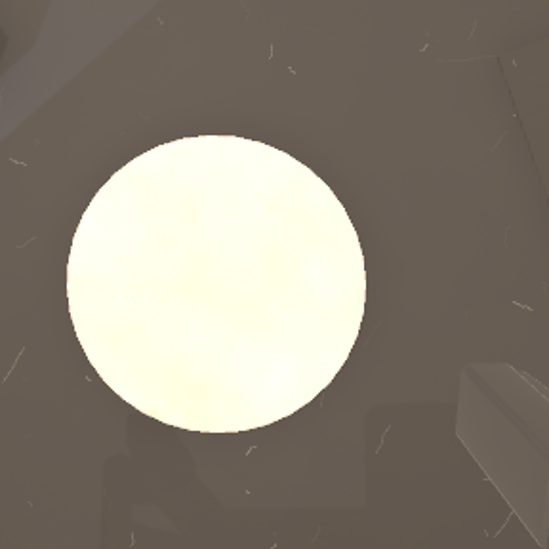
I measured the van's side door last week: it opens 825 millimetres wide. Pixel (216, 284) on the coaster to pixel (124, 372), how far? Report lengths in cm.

3.9

